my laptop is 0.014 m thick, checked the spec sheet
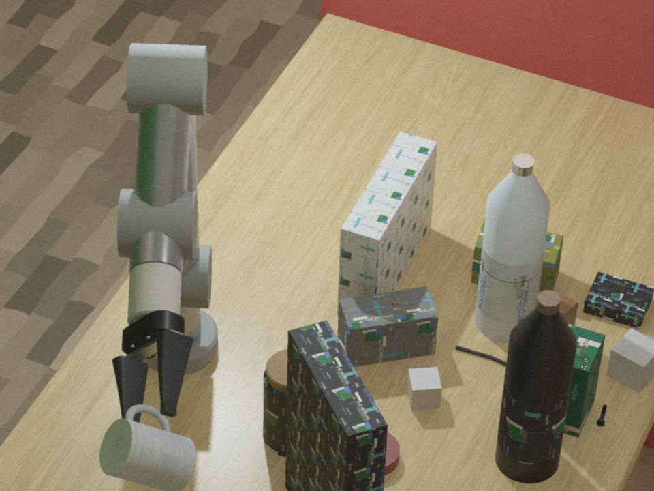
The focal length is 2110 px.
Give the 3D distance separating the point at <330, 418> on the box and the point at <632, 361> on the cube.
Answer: Roughly 0.58 m
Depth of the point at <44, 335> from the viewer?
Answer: Roughly 4.14 m
